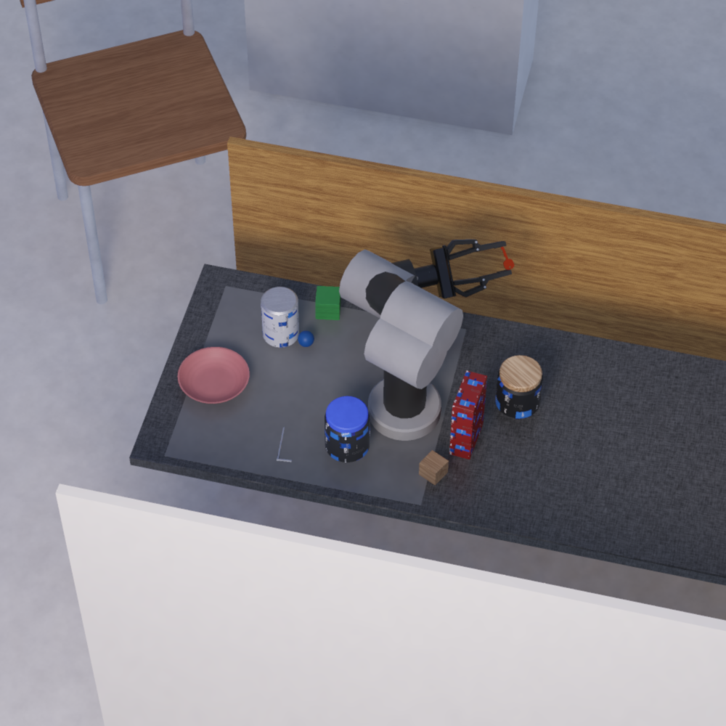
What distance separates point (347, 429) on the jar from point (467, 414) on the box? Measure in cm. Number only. 23
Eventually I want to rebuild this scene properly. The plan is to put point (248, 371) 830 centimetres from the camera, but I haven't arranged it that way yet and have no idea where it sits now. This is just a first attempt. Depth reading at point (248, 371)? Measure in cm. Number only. 392
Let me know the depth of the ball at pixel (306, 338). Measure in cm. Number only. 397
